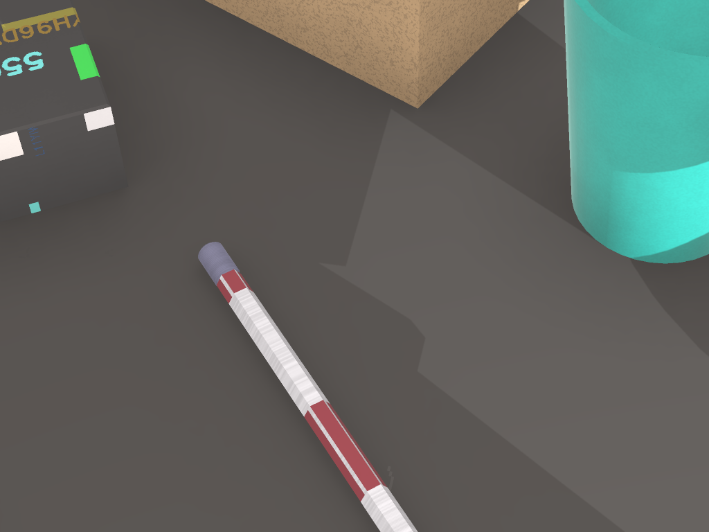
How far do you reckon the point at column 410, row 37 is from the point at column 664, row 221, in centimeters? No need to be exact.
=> Straight line: 10 cm.
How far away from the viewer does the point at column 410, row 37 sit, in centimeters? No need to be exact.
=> Somewhere near 44 cm.
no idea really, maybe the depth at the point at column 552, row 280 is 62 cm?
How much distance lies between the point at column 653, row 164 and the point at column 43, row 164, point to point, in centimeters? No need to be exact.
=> Just about 18 cm.
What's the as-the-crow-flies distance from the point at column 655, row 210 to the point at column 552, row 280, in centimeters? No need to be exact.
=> My estimate is 4 cm.
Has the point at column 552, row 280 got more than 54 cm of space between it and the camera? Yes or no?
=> no
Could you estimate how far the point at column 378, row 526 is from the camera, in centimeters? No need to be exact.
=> Roughly 36 cm.
